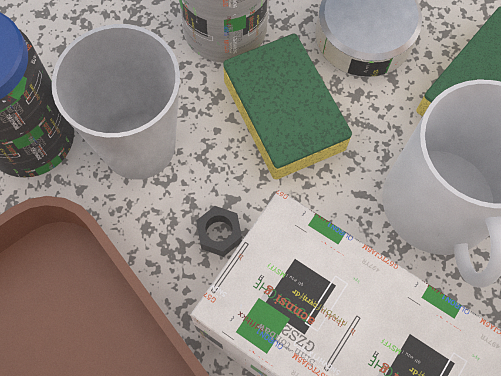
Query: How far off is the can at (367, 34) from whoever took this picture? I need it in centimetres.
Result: ~53 centimeters
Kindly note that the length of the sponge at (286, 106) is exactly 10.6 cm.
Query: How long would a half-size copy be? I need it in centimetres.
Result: 5.3 centimeters
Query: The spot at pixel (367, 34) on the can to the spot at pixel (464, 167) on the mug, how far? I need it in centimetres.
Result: ~13.2 centimeters
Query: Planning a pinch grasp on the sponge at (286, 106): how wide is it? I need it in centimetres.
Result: ~7 centimeters
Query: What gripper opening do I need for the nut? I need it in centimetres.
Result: ~3.2 centimeters
